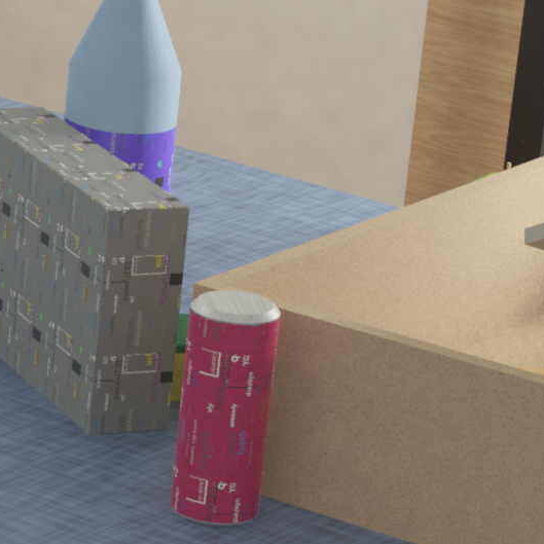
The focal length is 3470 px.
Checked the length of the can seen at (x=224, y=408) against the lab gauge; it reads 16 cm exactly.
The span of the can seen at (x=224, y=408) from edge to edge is 6 cm.
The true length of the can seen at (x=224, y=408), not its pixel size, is 16 cm.
